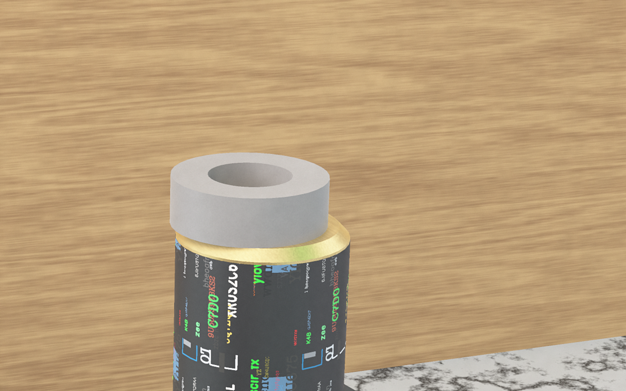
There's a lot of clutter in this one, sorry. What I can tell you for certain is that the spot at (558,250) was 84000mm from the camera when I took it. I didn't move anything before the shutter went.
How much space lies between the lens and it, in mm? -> Roughly 3897mm. The 84000mm figure must have the wrong number or unit.
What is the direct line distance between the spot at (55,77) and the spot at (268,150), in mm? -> ~425mm
